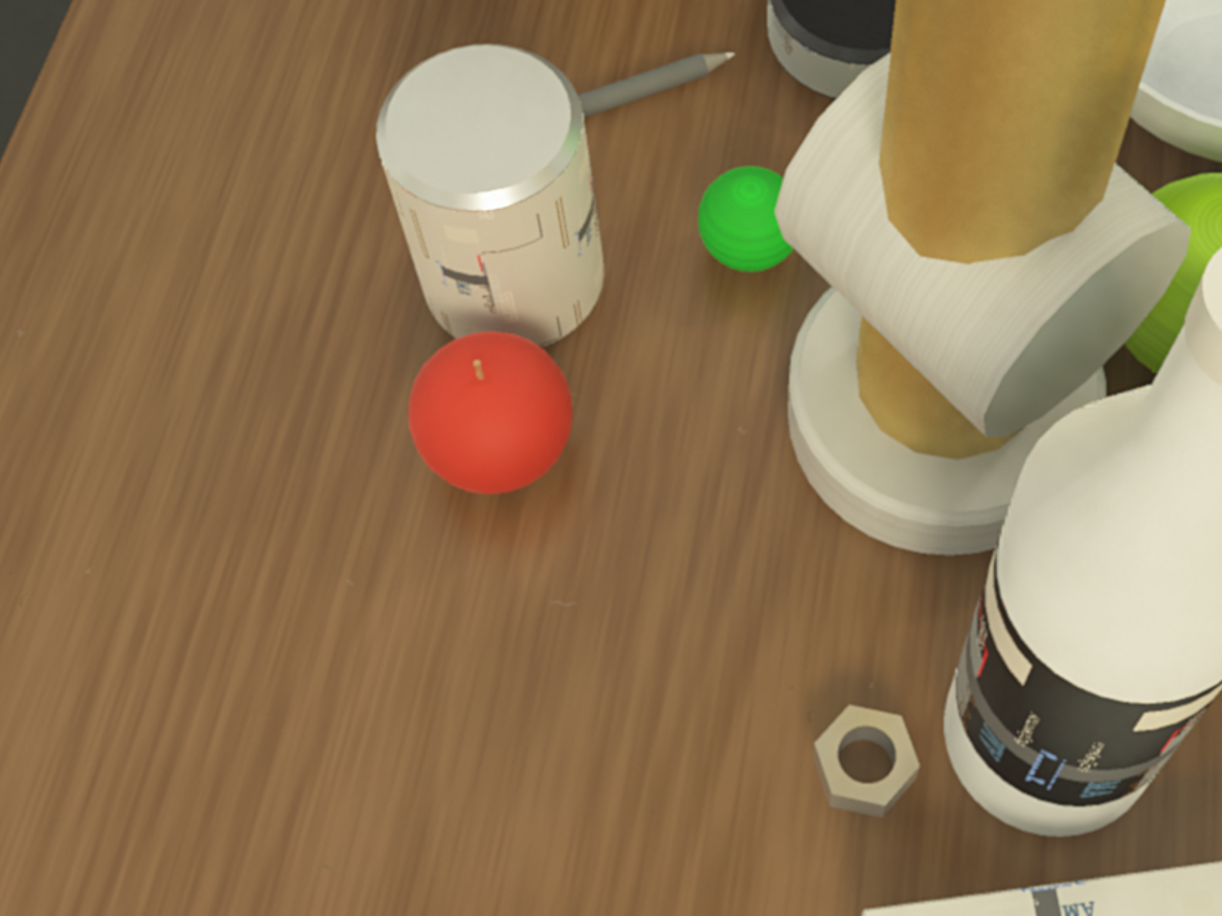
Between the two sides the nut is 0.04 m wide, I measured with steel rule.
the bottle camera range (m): 0.45
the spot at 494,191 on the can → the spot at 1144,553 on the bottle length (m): 0.31
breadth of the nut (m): 0.04
